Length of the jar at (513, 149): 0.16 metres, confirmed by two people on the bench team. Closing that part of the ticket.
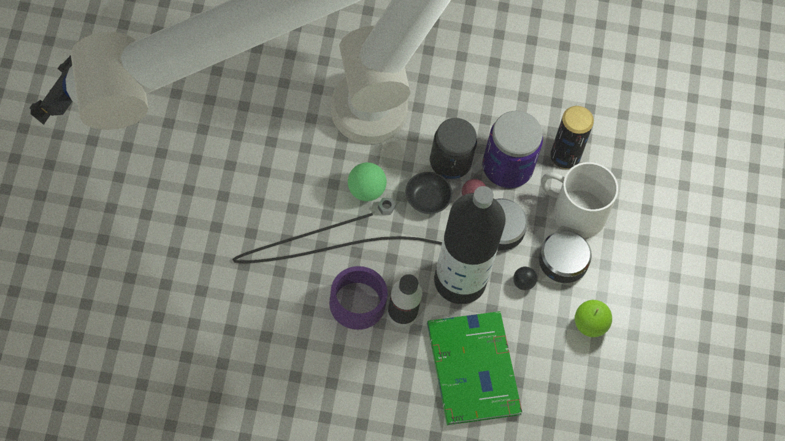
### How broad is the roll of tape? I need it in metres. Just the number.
0.1

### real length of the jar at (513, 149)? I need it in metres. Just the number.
0.16

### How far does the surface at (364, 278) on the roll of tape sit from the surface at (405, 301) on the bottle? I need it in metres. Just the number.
0.14

